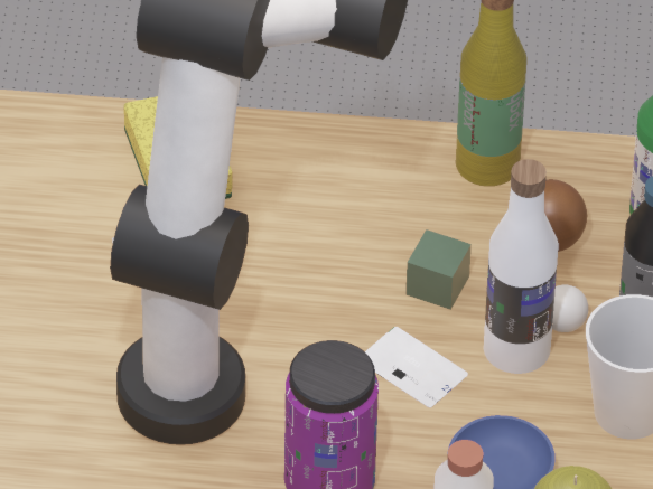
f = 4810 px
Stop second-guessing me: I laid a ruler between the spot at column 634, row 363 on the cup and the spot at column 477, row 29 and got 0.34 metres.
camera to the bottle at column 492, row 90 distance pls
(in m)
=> 4.4 metres
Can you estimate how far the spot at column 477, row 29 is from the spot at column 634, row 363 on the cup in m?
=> 0.34 metres
